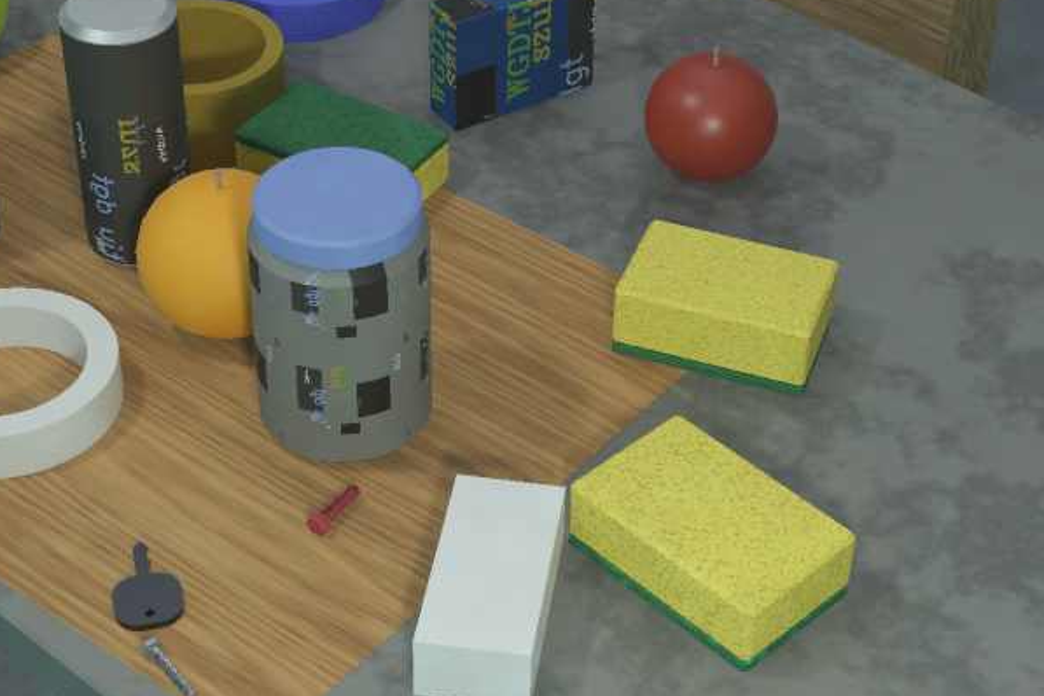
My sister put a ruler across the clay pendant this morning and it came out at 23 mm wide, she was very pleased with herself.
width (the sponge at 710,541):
72 mm
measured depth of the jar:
883 mm
